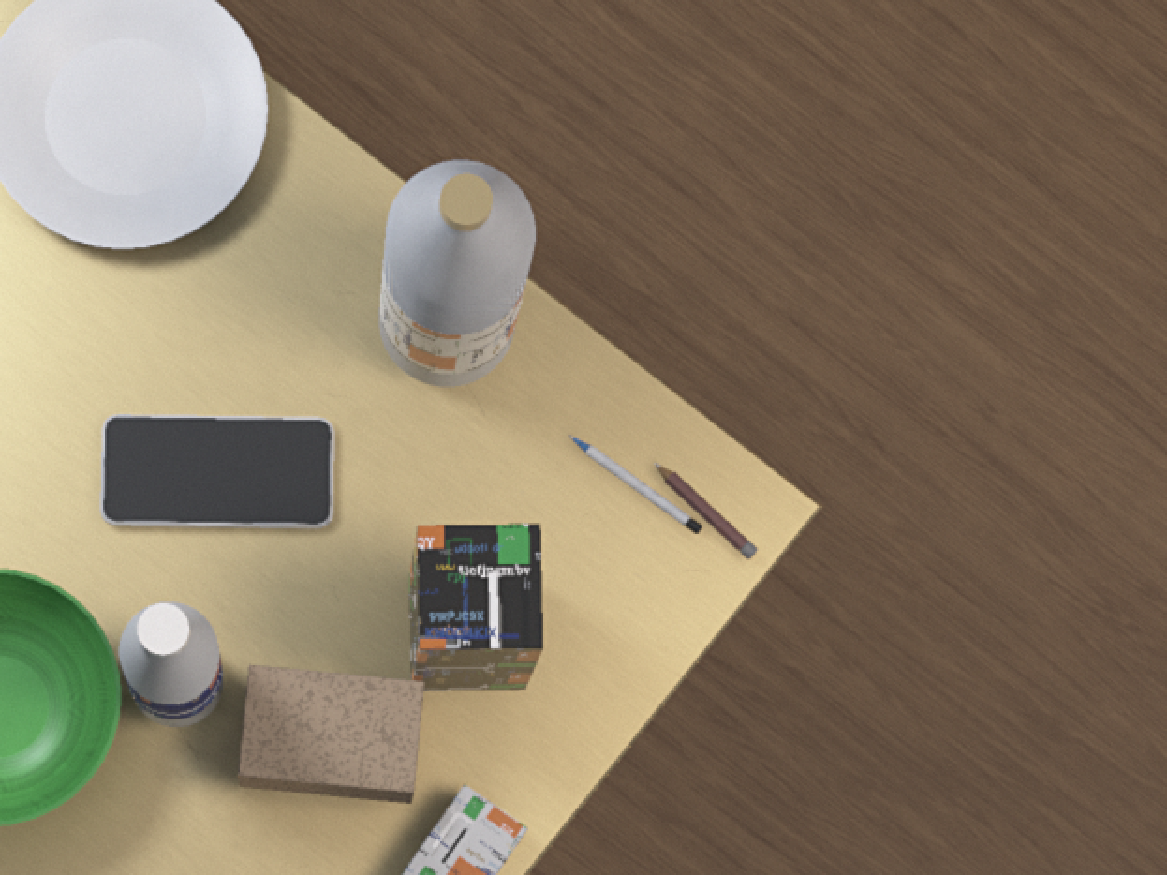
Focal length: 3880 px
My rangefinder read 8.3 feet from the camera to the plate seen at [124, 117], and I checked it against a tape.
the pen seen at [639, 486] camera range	8.2 feet.
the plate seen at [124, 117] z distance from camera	8.3 feet.
